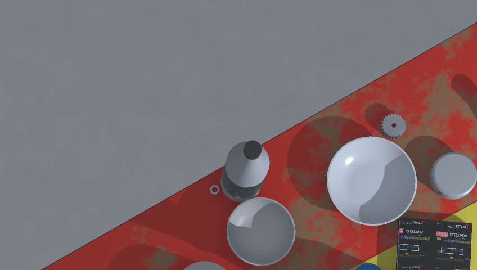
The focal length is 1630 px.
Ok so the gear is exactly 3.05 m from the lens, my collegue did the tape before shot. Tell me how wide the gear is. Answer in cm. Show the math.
Distance ~ 305.0 cm (given)
Endpoints: (383, 118), (403, 133)
Apparent span = sqrt((403 - 383)**2 + (133 - 118)**2) = 25 px
Real span = distance * apparent span / focal length = 305.0 * 25 / 1630 = 4.7 cm
